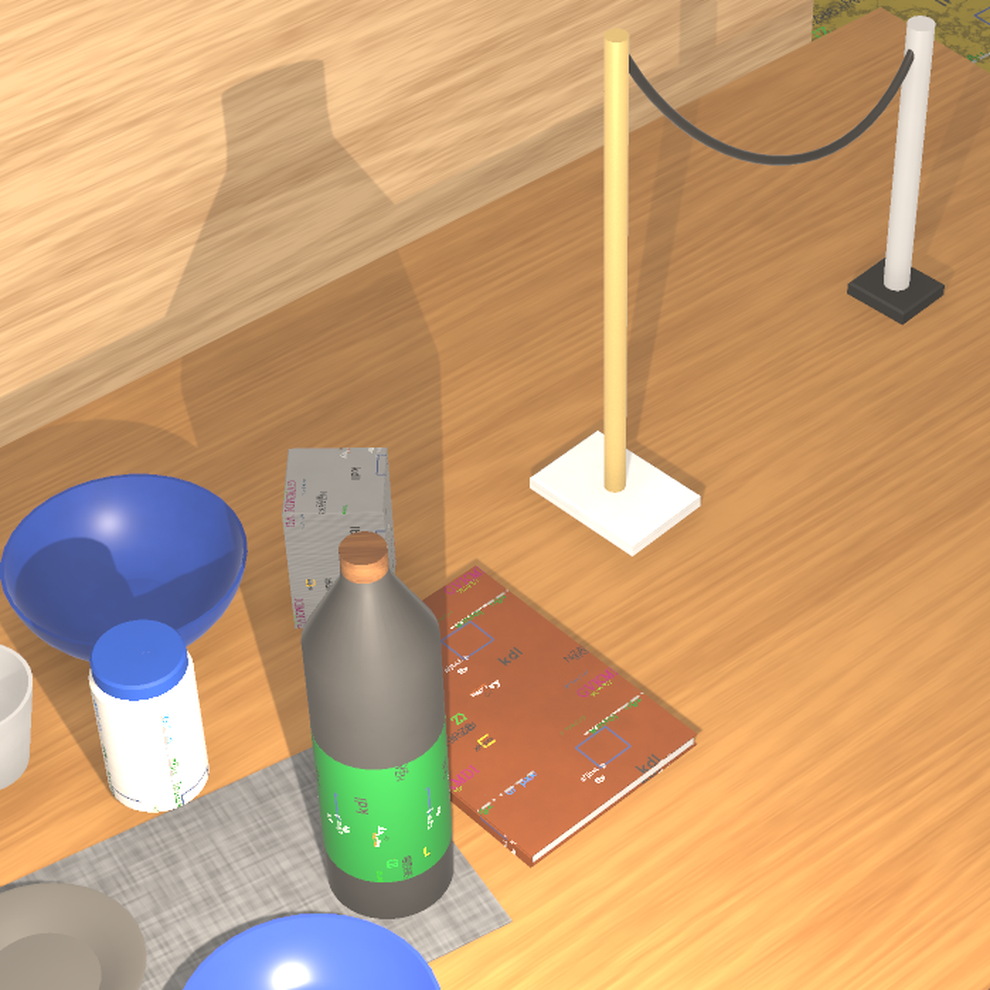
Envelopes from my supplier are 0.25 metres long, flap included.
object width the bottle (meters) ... 0.09
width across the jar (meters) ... 0.07
